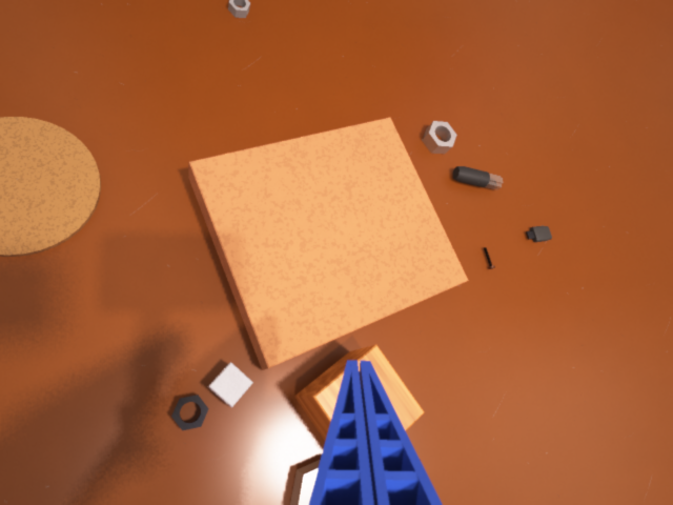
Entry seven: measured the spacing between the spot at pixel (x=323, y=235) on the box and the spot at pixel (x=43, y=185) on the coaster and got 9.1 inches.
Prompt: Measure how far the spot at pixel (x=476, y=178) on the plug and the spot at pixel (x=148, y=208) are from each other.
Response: I get 13.3 inches.

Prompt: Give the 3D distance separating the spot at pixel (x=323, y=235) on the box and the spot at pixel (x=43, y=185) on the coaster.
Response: Based on your figure, 9.1 inches.

